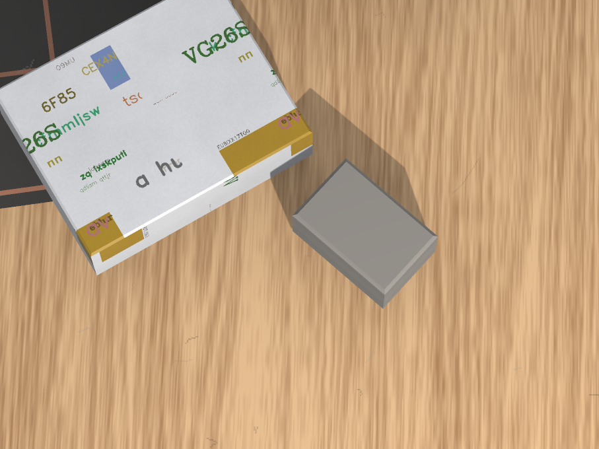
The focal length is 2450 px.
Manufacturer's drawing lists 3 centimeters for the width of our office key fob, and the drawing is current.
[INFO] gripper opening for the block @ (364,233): 4.5 centimeters
